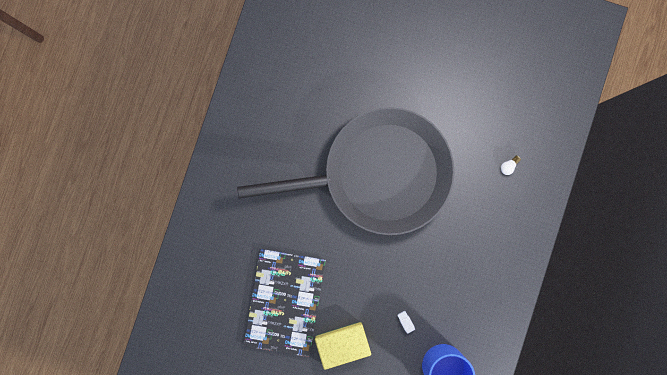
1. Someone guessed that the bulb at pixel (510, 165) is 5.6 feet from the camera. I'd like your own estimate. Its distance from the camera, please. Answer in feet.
4.1 feet
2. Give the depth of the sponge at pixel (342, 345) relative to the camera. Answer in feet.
4 feet
